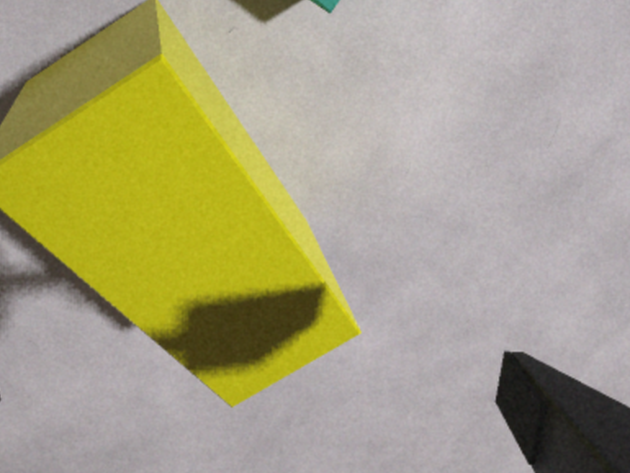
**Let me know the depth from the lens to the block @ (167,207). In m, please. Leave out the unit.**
0.119

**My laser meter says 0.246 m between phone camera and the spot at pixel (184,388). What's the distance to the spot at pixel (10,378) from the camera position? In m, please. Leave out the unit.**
0.213

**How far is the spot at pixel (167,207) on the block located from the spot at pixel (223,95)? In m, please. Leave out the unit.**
0.07

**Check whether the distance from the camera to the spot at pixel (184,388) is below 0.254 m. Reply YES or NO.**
YES

